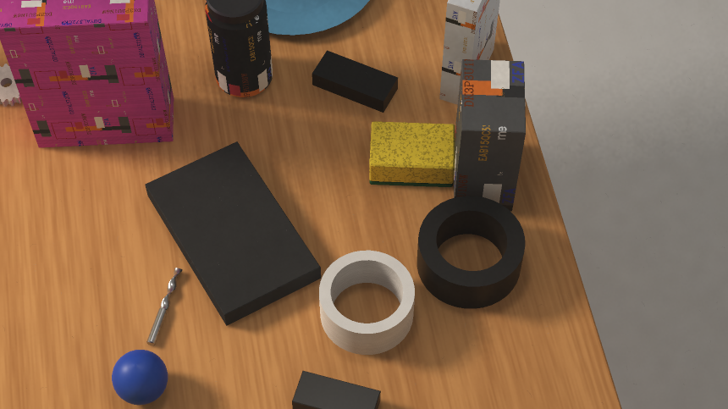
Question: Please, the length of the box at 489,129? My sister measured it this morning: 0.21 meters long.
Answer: 0.21 meters

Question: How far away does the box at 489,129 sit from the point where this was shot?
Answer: roughly 1.88 meters

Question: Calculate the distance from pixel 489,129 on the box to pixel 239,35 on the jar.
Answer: roughly 0.43 meters

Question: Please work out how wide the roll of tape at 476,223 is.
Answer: roughly 0.15 meters

